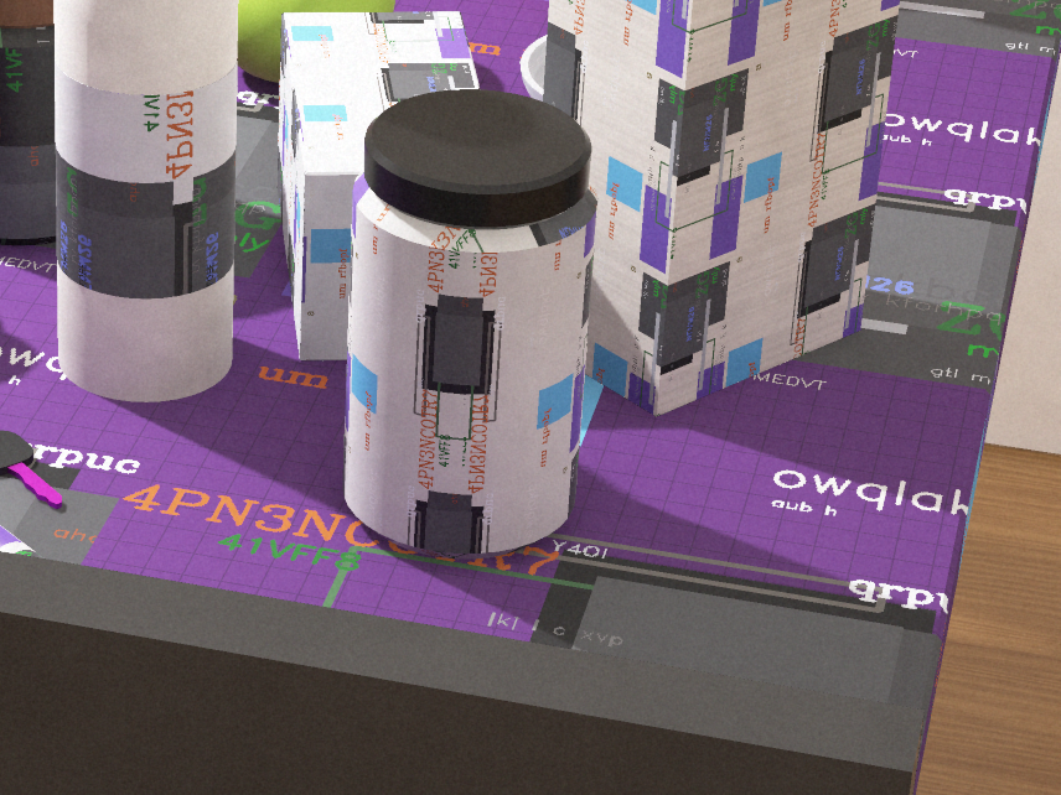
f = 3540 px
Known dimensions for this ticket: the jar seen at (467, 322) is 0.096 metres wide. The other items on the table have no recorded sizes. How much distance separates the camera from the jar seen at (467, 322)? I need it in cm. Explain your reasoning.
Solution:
Actual size: about 9.6 cm, as given
Edge pixels: (348, 319), (588, 328)
Size in the image = sqrt((588 - 348)^2 + (328 - 319)^2) = 240 px
Depth = focal length * actual size / size in the image = 3540 * 9.6 / 240 = 141.6 cm
